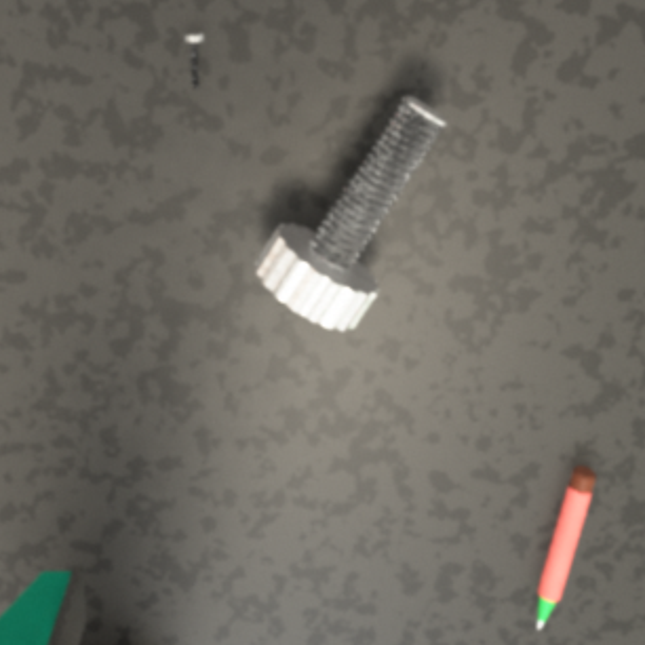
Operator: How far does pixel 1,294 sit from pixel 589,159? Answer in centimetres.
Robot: The straight-line distance between pixel 589,159 and pixel 1,294 is 25.6 centimetres.
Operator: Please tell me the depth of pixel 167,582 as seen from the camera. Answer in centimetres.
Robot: Pixel 167,582 has a depth from the camera of 49.5 centimetres.
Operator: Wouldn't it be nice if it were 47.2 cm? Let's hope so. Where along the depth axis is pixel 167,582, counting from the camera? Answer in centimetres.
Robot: Relative to the camera, pixel 167,582 sits at a depth of 49.5 centimetres.
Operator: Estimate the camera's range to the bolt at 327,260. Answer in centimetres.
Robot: The bolt at 327,260 is at a depth of 39.2 centimetres.
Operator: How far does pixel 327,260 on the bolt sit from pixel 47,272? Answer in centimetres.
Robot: The Euclidean distance from pixel 327,260 on the bolt to pixel 47,272 measures 12.5 centimetres.
